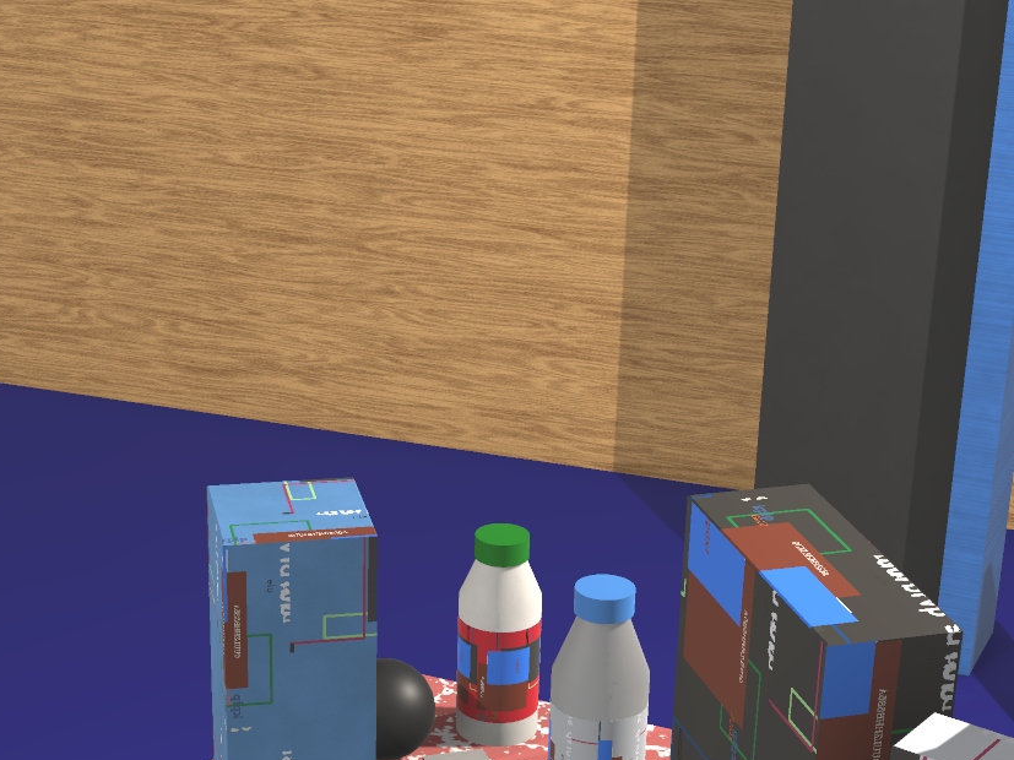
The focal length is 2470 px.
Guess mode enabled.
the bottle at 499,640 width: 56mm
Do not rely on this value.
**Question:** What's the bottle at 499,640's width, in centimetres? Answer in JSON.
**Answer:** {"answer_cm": 4.5}

